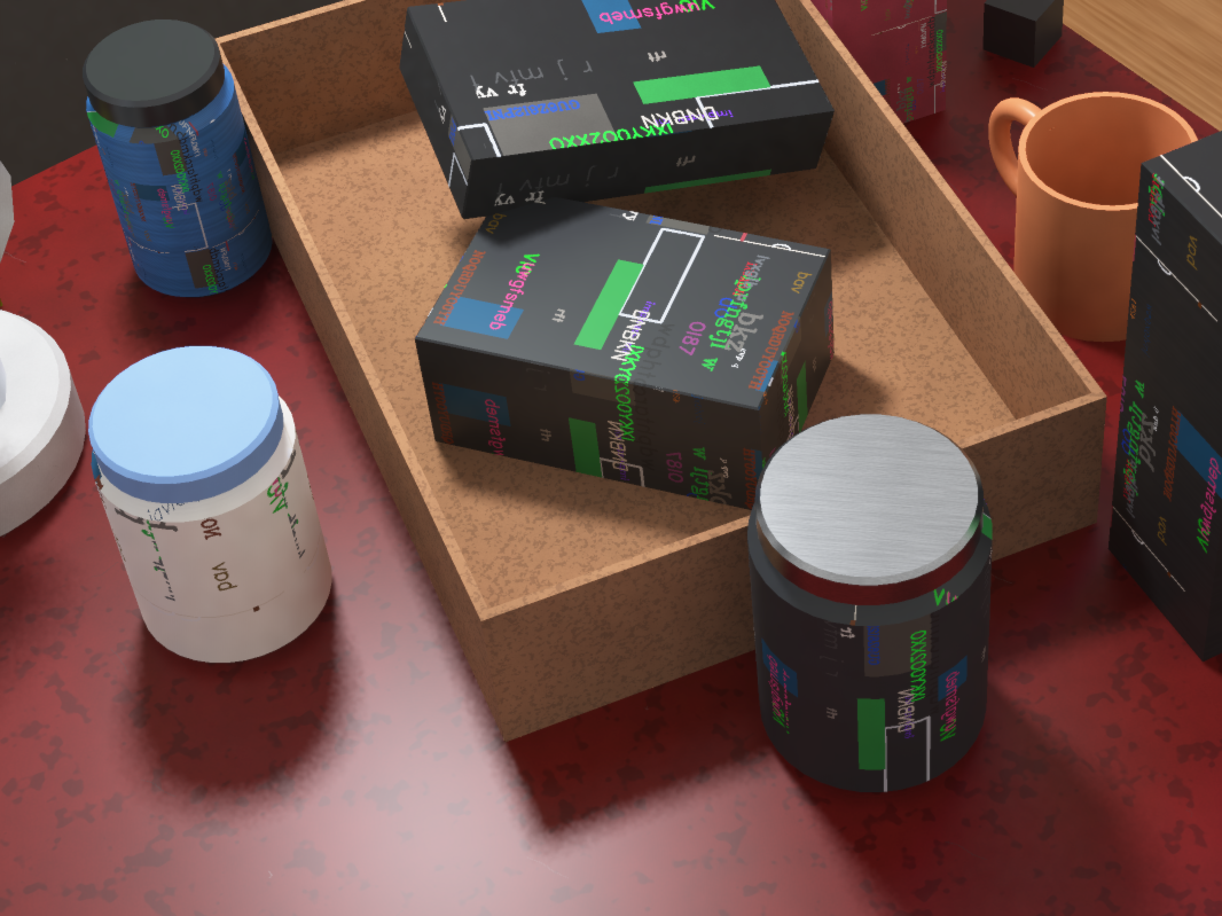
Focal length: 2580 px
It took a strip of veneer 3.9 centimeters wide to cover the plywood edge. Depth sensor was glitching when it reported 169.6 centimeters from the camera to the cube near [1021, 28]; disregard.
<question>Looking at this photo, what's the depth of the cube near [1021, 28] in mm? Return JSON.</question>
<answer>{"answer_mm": 1249}</answer>
